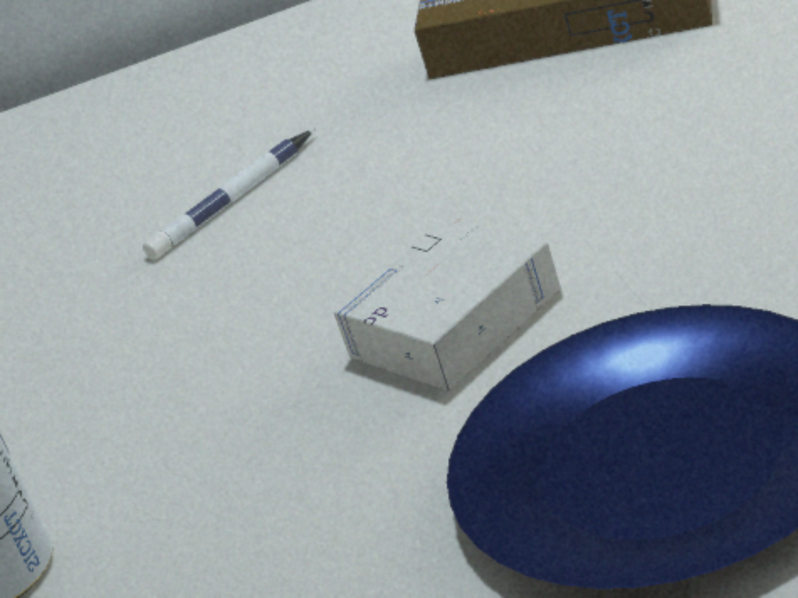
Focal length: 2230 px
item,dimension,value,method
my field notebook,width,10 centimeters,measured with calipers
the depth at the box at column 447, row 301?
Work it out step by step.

Actual size ≈ 10.9 cm
Endpoints: (375, 365), (526, 237)
Apparent size = √((526 − 375)² + (365 − 237)²) = 198 px
Distance = focal length × actual size / apparent size = 2230 × 10.9 / 198 = 122.8 cm
